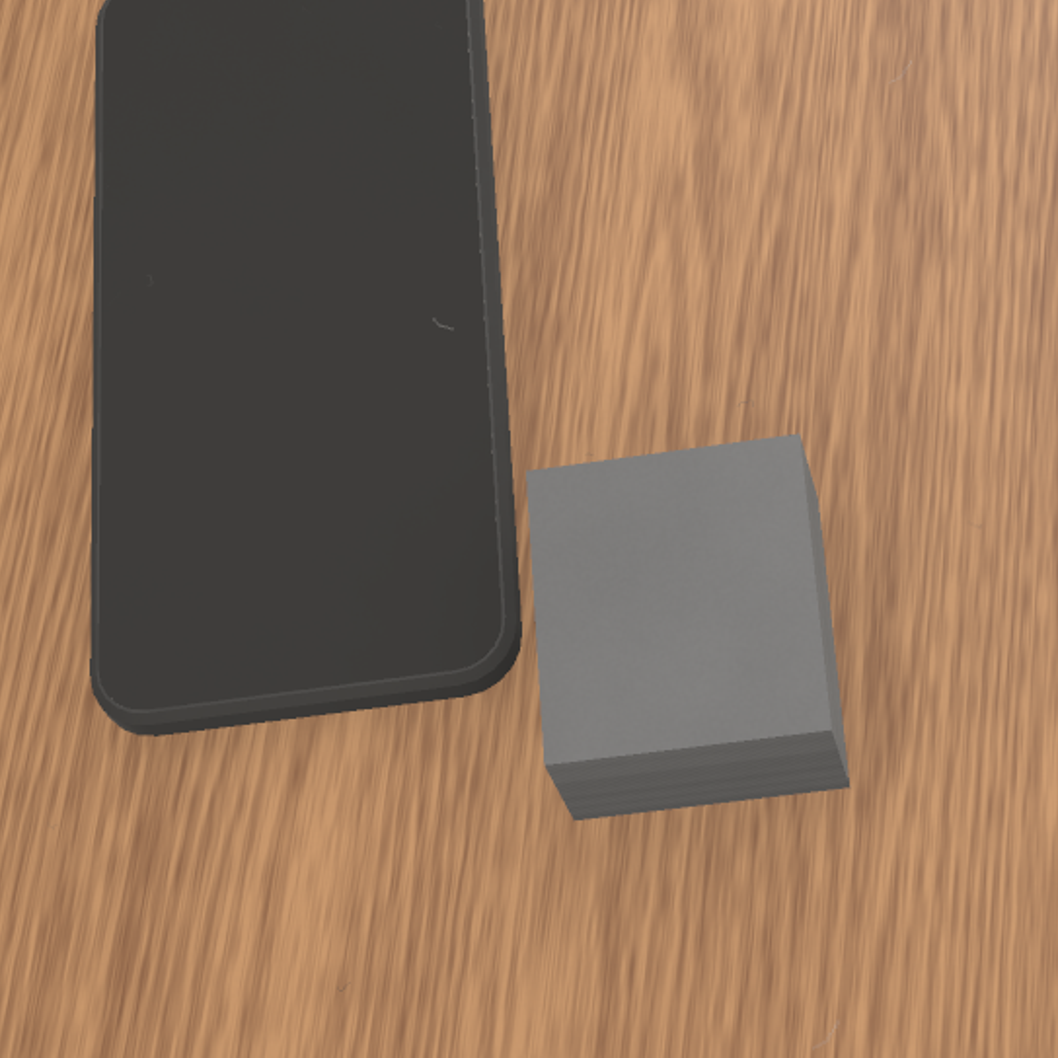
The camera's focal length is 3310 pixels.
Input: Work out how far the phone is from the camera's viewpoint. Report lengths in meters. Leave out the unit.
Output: 0.561
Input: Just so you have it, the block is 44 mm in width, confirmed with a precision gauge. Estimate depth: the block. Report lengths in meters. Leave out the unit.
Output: 0.493
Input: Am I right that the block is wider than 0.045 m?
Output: No.
